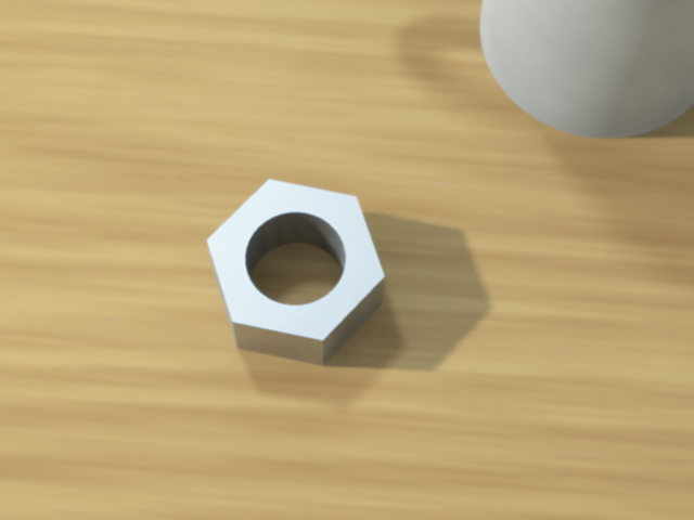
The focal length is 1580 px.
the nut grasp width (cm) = 3.9
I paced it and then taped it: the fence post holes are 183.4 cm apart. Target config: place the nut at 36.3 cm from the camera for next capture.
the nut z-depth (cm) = 39.8
